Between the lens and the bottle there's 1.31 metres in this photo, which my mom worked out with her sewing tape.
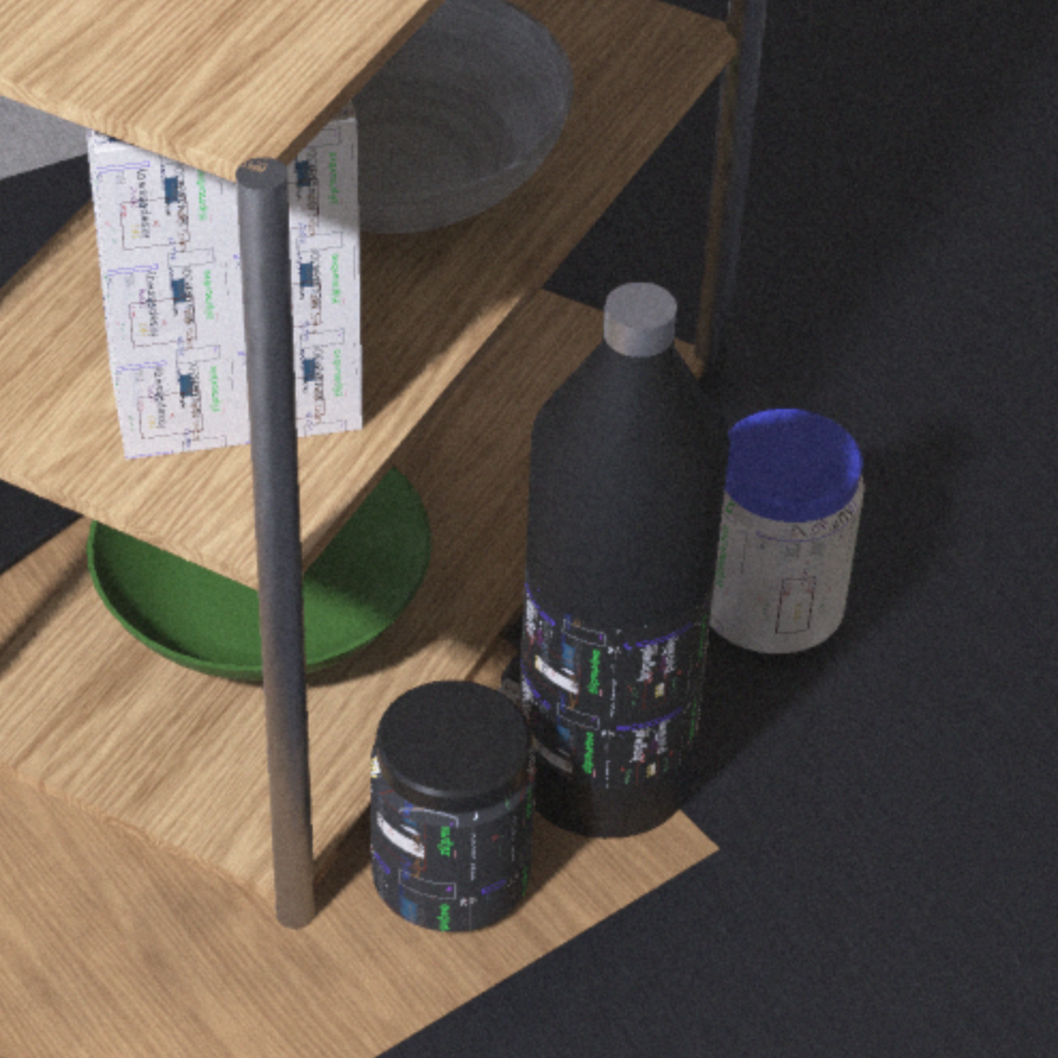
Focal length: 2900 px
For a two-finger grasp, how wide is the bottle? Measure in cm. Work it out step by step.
Distance from the camera = 131.0 cm (your figure)
Endpoints: (528, 554), (714, 567)
Size in the image = sqrt((714 - 528)^2 + (567 - 554)^2) = 186 px
Physical size = distance from the camera * size in the image / focal length = 131.0 * 186 / 2900 = 8.4 cm
